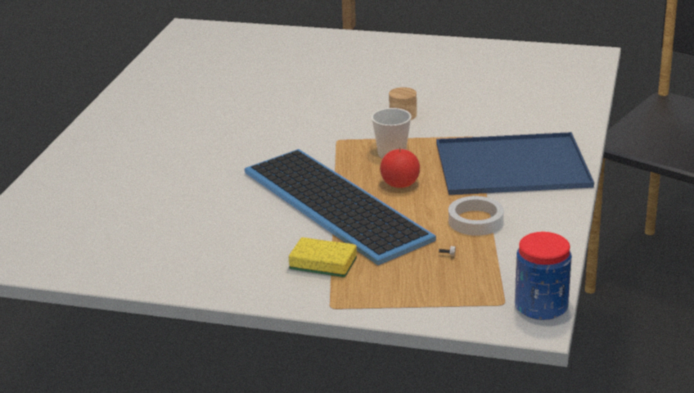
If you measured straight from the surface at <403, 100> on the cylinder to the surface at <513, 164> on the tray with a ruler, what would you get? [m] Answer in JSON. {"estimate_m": 0.3}
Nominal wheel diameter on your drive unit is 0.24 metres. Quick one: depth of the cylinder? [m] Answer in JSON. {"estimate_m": 2.67}
